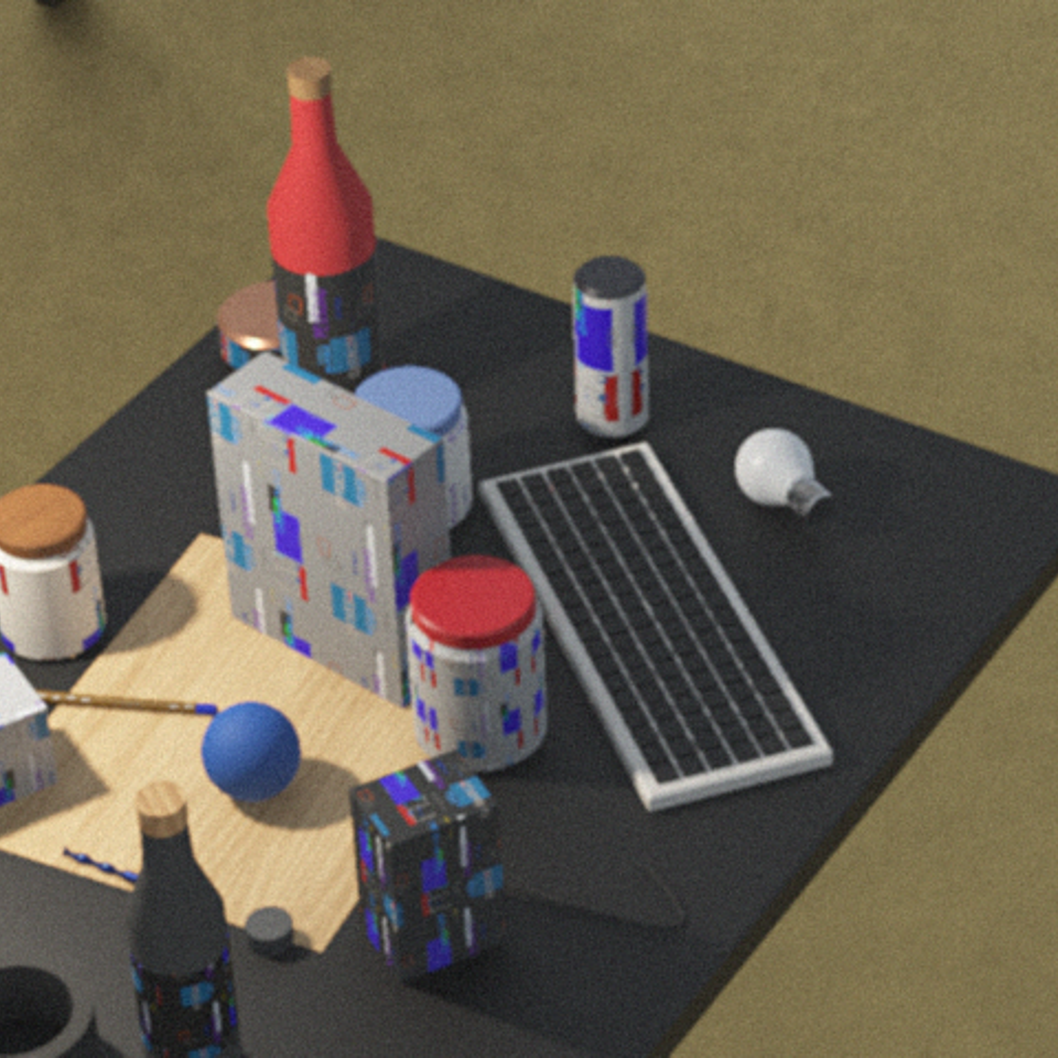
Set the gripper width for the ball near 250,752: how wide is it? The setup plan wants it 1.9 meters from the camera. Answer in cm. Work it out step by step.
Distance from the camera: about 250.9 cm
Edge pixels: (201, 751), (300, 751)
Apparent size = 300 - 201 = 99 px
Focal length: about 3820 px
Actual size = distance from the camera * apparent size / focal length = 250.9 * 99 / 3820 = 6.5 cm
